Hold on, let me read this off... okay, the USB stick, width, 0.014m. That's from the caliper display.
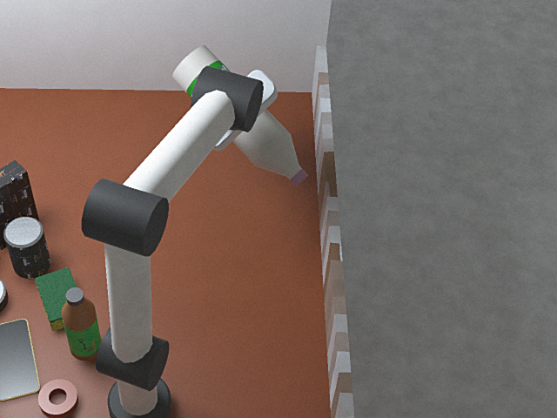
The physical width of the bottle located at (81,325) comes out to 0.06m.
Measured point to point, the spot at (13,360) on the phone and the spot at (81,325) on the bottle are 0.18m apart.
